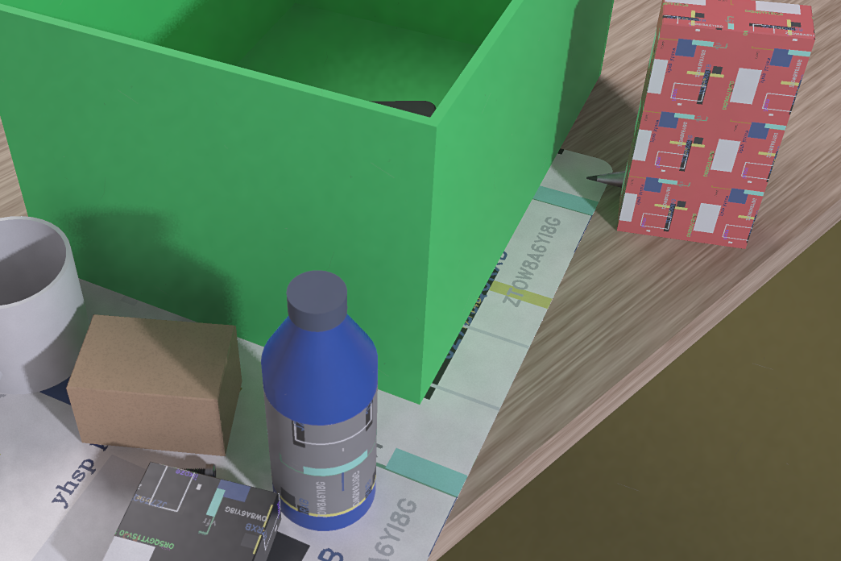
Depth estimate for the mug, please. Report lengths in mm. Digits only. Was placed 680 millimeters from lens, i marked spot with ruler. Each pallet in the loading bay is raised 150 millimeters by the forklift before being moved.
680
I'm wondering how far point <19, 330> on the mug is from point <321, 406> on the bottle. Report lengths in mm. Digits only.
223
